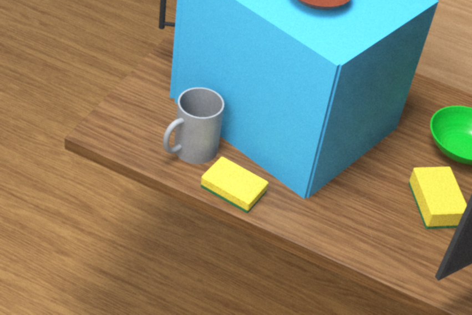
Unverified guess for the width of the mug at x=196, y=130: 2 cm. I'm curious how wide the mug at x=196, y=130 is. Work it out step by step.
Distance ~ 137.3 cm
Edges: (172, 122), (220, 128)
Apparent size = sqrt((220 - 172)**2 + (128 - 122)**2) = 48 px
Focal length ~ 840 px
Physical size = distance * apparent size / focal length = 137.3 * 48 / 840 = 7.8 cm
